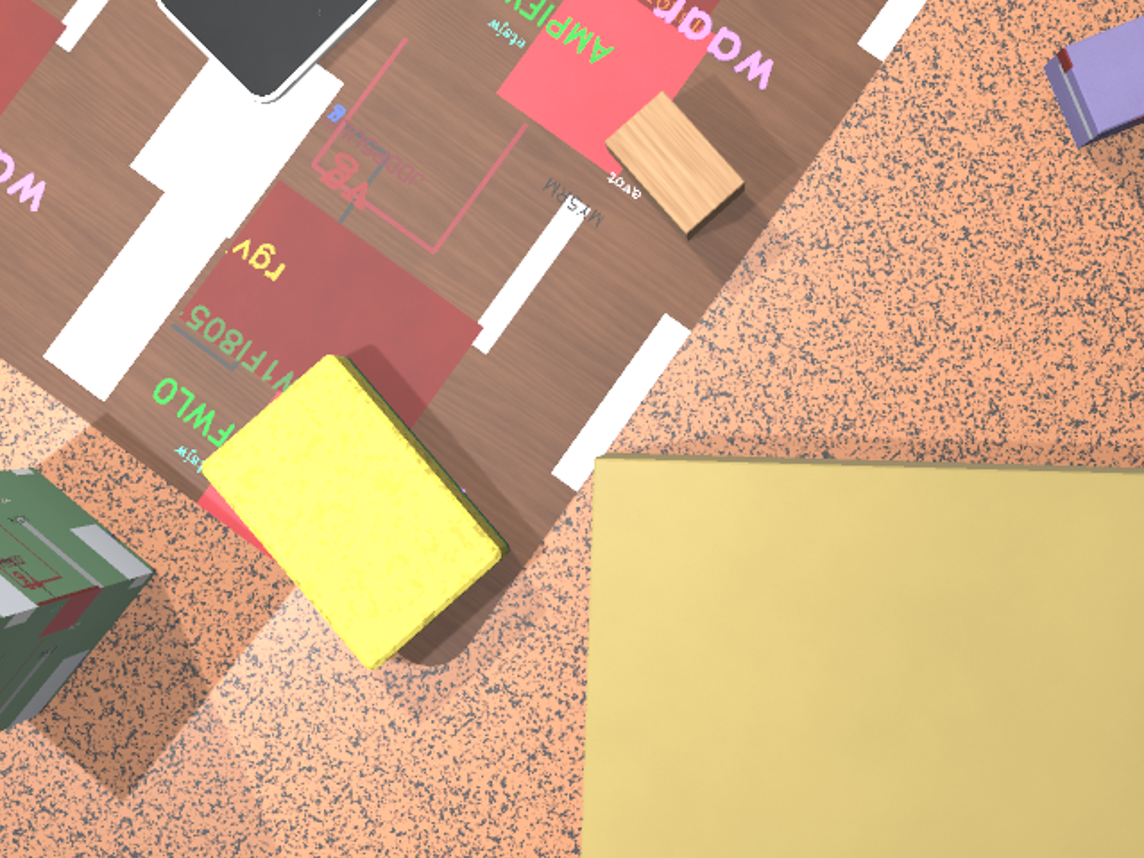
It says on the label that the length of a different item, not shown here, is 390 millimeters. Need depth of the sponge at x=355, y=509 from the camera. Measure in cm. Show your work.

True size ≈ 10.3 cm
Edges: (267, 407), (441, 610)
Size in the image = √((441 − 267)² + (610 − 407)²) = 267 px
Focal length ≈ 1920 px
Depth = focal length × true size / size in the image = 1920 × 10.3 / 267 = 74.1 cm
